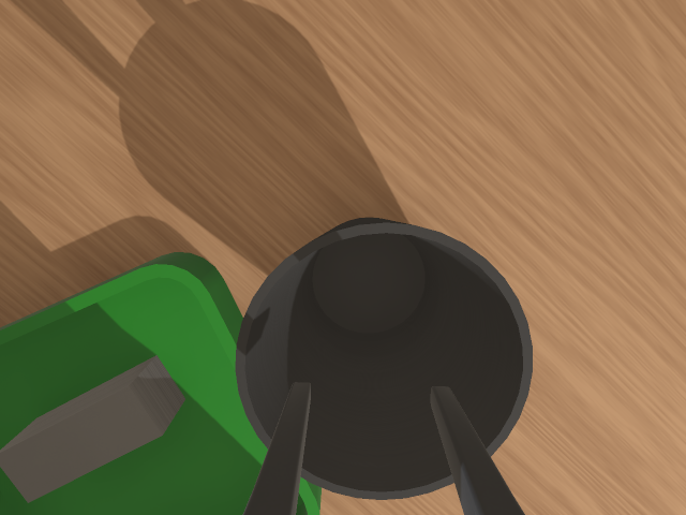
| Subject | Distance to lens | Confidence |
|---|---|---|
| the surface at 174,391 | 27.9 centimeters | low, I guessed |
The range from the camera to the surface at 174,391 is 26.7 centimeters.
